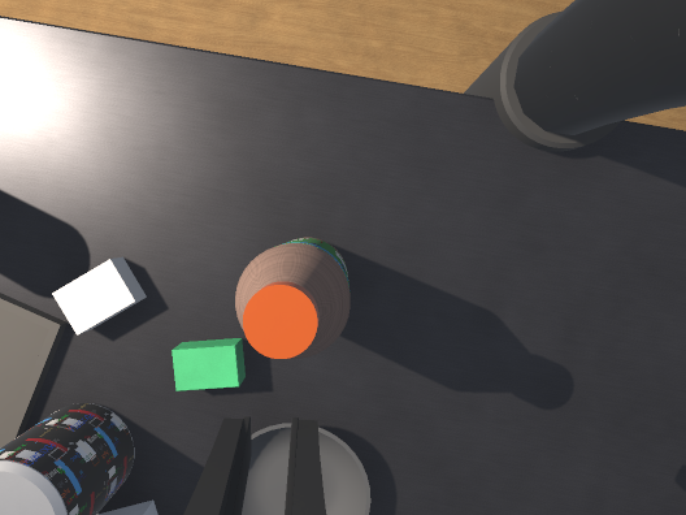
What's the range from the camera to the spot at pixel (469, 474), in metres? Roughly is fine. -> Close to 0.42 m.
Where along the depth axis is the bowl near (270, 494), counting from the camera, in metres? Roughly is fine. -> I'd estimate 0.41 m.
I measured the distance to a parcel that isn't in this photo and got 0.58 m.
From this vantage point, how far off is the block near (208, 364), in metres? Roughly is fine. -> 0.38 m, roughly.
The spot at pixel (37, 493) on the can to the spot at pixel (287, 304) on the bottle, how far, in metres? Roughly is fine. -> roughly 0.2 m
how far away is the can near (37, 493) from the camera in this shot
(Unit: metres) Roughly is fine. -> I'd estimate 0.3 m.
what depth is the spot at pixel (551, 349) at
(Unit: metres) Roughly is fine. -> It's about 0.41 m away.
